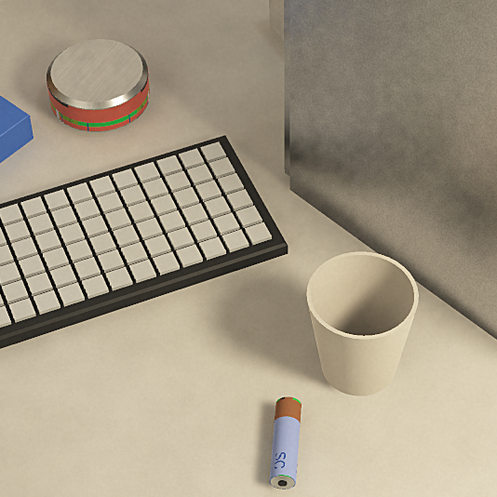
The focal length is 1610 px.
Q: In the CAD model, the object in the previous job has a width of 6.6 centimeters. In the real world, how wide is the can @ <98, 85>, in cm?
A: 8.3 centimeters
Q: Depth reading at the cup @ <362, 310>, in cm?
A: 117.4 centimeters
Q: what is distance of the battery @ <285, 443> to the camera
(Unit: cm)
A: 110.9 centimeters
